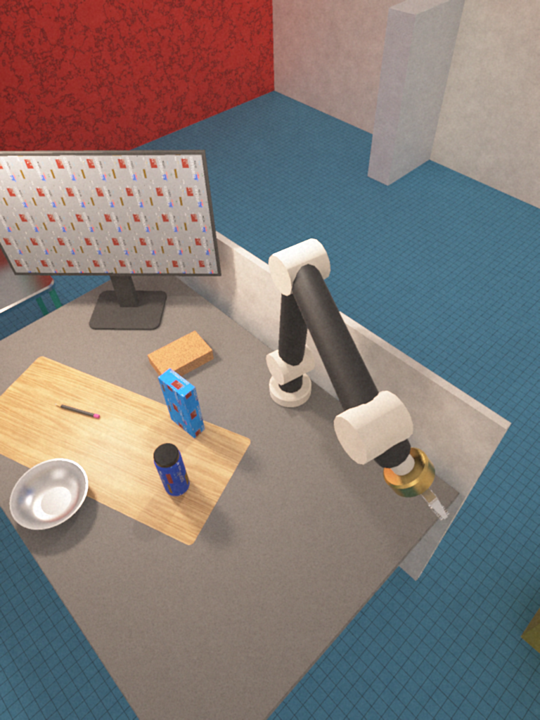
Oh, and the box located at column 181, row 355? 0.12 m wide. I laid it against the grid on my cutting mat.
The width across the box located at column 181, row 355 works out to 0.12 m.
